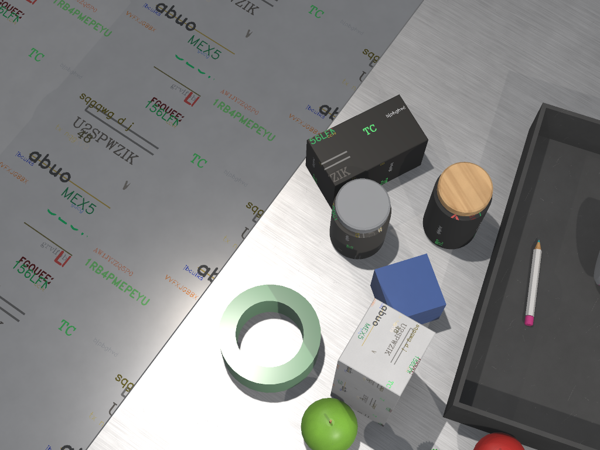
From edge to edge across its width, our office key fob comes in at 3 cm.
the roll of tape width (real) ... 11 cm
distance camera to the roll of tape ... 120 cm
